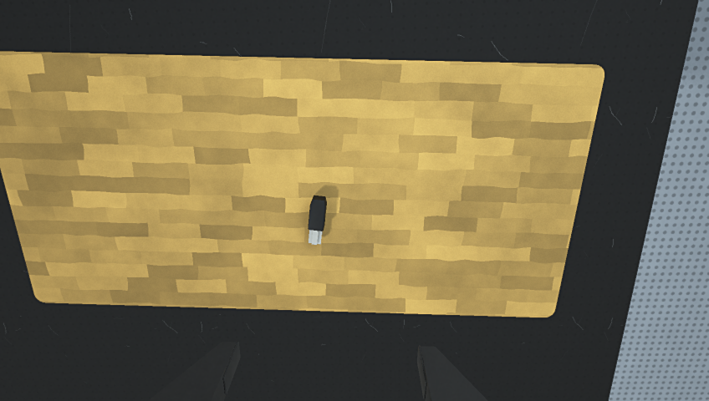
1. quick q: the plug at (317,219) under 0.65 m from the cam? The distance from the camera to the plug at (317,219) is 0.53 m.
yes
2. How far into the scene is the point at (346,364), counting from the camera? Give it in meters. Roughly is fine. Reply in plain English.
Depth: 0.63 m.
